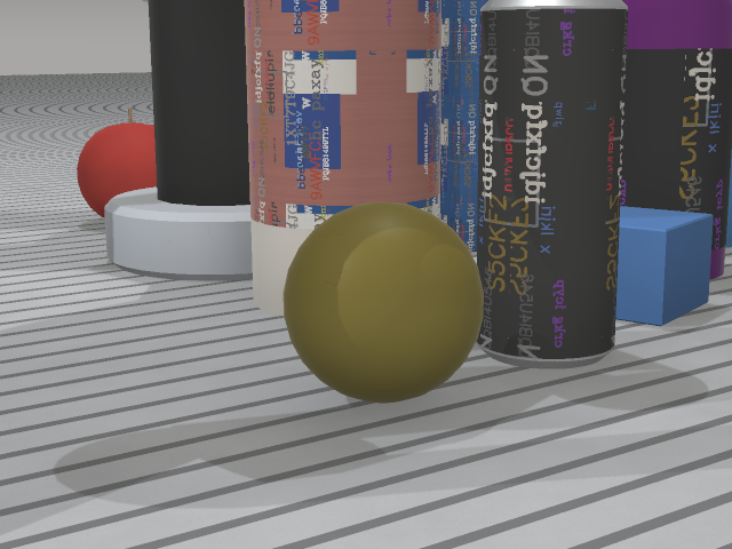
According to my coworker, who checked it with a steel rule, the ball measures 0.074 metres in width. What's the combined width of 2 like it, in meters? Going by the figure you gave, it's 0.148 metres.
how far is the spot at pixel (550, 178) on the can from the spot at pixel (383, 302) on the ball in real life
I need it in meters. I get 0.105 metres.
